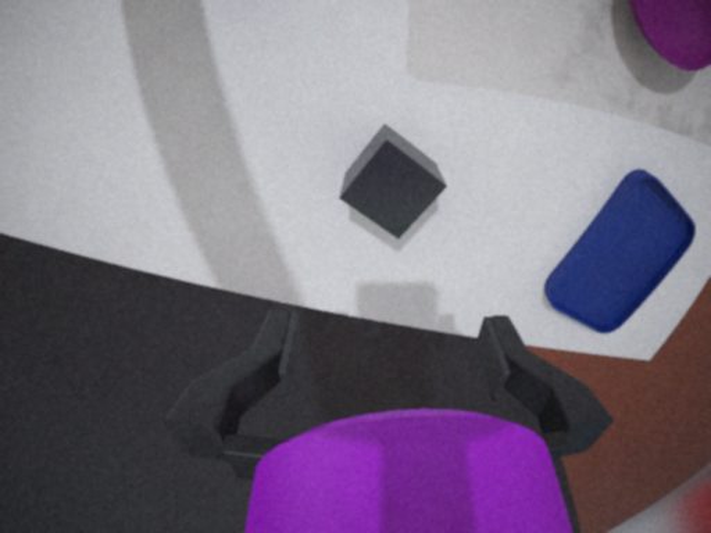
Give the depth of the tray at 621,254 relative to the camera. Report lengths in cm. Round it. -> 24 centimeters
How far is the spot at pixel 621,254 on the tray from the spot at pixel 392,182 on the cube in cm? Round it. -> 20 centimeters
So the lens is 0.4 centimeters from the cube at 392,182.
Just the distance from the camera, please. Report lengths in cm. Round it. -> I think there's been a mix-up: it looks like 19 centimeters, not 0.4 centimeters.
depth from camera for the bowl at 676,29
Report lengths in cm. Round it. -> 14 centimeters
